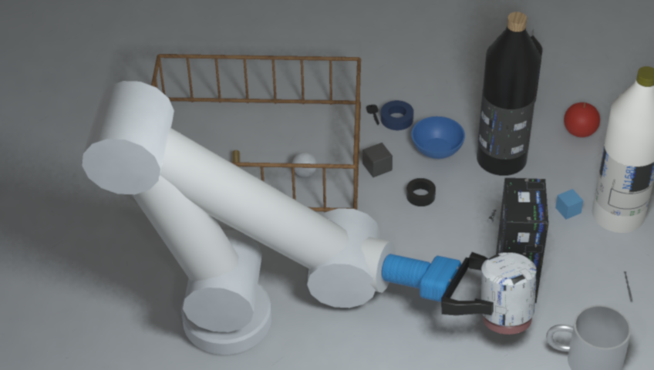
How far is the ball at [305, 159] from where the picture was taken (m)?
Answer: 2.28 meters
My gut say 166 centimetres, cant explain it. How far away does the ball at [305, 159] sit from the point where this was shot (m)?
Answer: 2.28 meters
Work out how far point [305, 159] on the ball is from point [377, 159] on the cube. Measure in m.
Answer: 0.12 meters
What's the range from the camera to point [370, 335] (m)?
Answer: 2.07 meters
